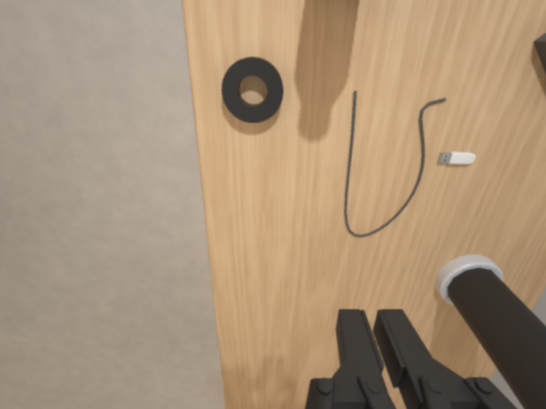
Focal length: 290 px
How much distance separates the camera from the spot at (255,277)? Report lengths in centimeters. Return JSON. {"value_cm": 46.6}
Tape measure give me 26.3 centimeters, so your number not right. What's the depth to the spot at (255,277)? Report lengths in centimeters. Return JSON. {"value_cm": 26.3}
